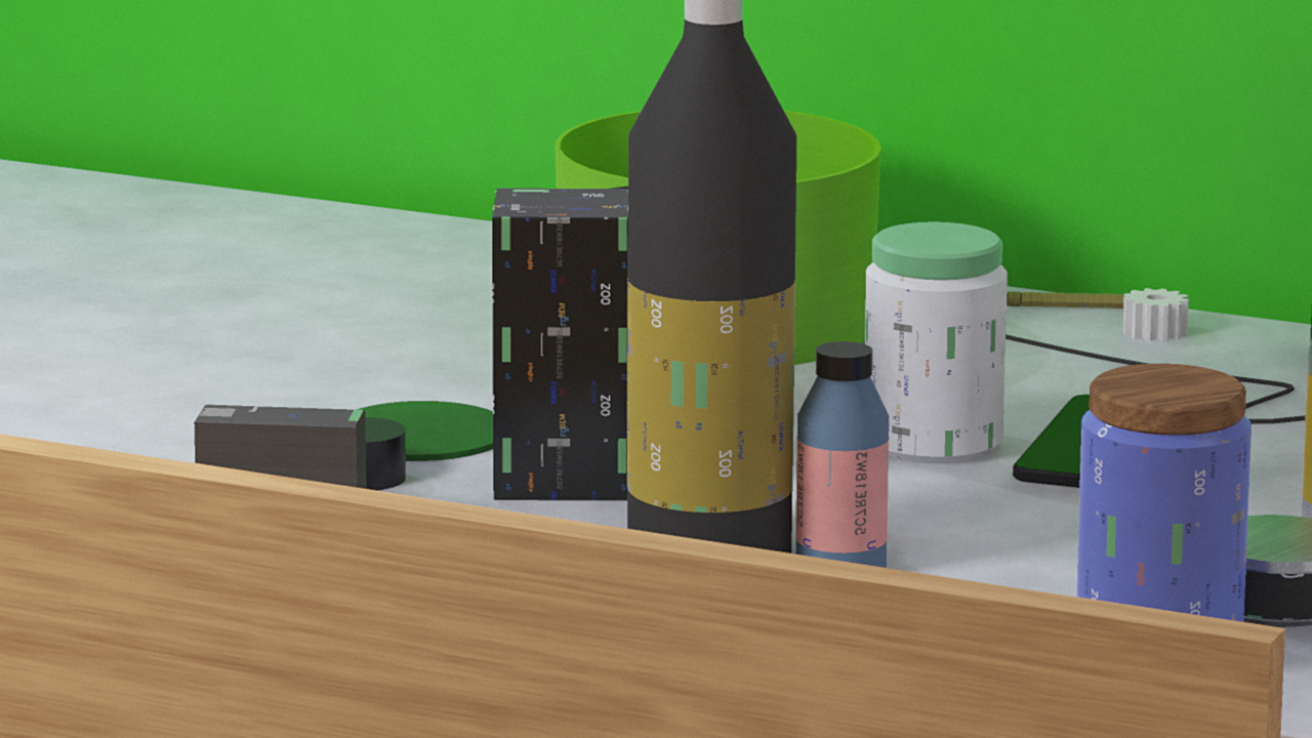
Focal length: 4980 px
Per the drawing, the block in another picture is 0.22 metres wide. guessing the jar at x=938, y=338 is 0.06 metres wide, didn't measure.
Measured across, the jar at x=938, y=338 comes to 0.08 metres.
